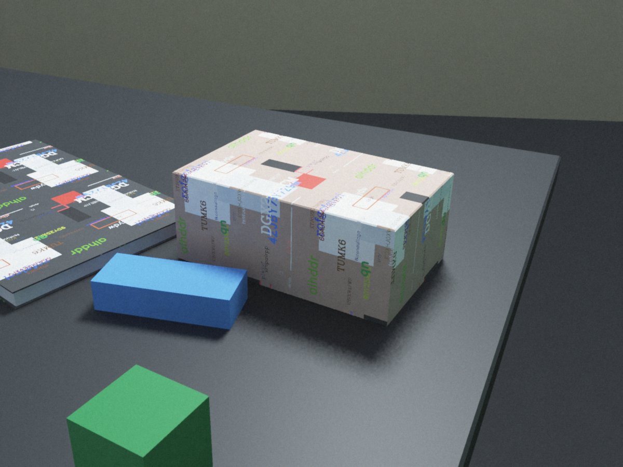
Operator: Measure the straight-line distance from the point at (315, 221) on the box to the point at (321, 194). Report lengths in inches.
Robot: 0.9in.
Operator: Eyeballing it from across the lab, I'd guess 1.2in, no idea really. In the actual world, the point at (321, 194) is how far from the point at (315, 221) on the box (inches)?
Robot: 0.9in.
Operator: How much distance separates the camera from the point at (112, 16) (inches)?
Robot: 129.1in.
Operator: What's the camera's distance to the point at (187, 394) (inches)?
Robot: 12.2in.
